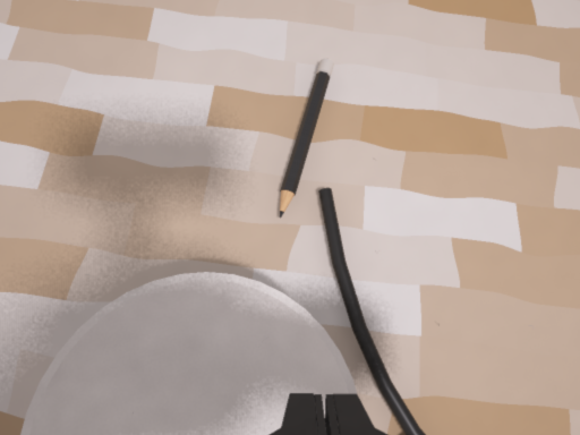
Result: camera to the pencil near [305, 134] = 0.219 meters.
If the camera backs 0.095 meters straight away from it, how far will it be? Going by the figure you gave, it's 0.314 meters.
